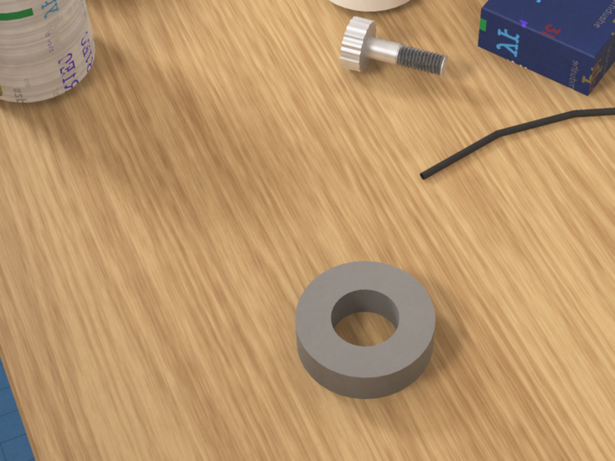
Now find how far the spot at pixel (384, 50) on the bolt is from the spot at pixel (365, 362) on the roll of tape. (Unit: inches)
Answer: 7.8 inches
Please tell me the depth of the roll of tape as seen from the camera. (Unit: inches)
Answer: 25.3 inches
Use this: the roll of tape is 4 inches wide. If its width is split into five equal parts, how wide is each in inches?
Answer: 0.8 inches
